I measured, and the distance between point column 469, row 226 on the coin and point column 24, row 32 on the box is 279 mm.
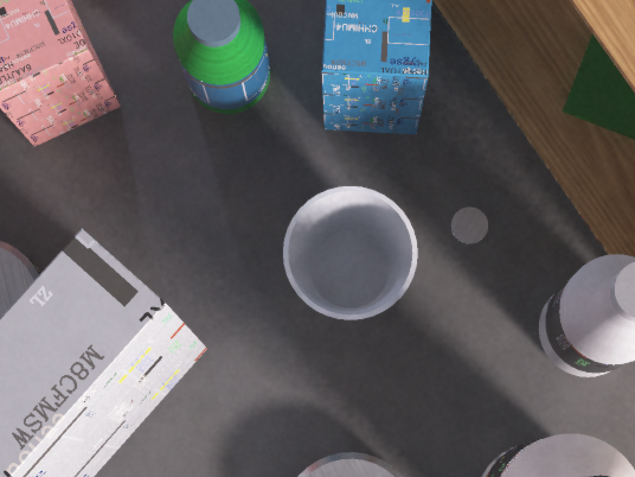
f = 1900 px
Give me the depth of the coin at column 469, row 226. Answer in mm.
About 1067 mm
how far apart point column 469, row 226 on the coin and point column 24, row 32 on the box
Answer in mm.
279 mm
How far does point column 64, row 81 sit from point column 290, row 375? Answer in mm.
About 212 mm
